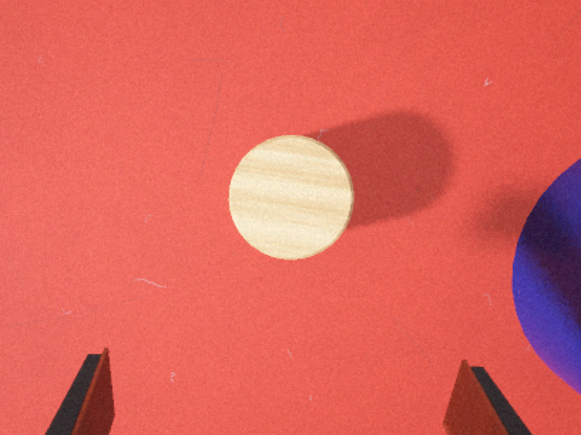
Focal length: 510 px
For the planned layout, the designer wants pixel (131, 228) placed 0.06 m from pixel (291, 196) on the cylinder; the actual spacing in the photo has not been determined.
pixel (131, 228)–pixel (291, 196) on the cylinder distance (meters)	0.07
